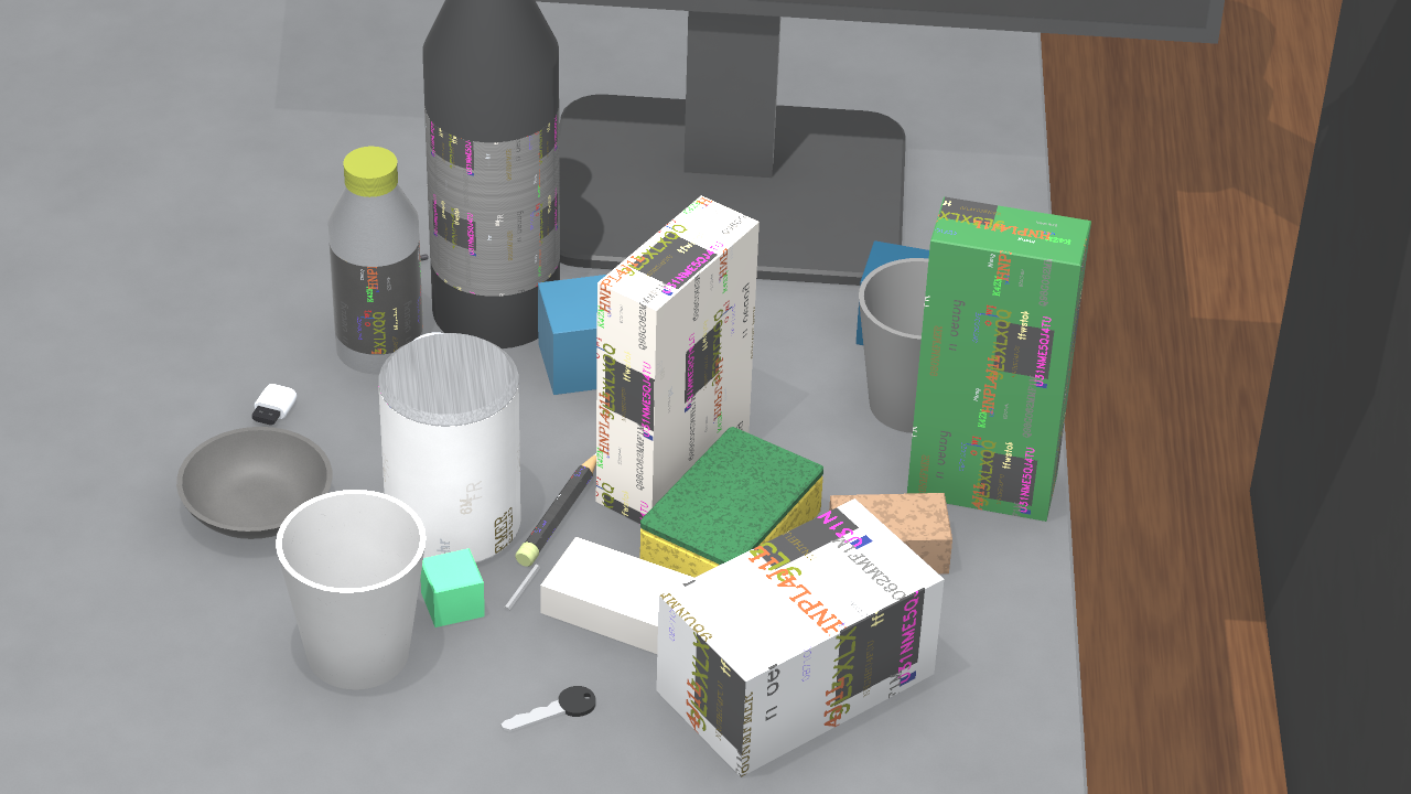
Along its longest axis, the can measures 0.12 meters.
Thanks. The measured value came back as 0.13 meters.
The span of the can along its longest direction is 0.13 meters.
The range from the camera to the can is 1.84 meters.
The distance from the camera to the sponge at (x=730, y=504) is 1.91 meters.
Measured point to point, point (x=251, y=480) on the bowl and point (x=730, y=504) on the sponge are 0.3 meters apart.
